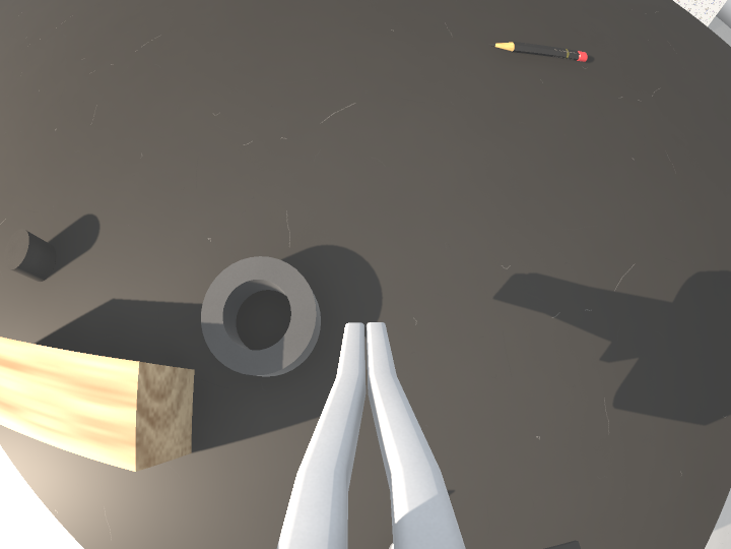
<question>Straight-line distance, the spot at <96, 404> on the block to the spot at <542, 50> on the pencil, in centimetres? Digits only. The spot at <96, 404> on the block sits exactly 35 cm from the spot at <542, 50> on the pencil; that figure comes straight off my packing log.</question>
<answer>35</answer>
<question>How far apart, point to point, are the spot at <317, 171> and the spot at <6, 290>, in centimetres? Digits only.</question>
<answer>24</answer>
